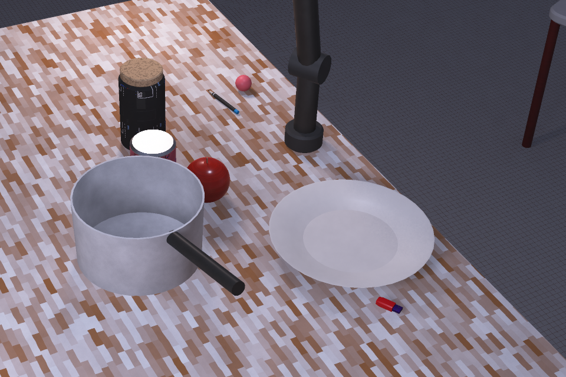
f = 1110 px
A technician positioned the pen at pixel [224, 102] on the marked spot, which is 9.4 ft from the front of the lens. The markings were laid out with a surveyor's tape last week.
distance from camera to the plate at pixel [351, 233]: 8.2 ft
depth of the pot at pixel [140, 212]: 8.2 ft
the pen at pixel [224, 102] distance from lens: 9.4 ft
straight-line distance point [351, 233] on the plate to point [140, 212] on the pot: 1.6 ft
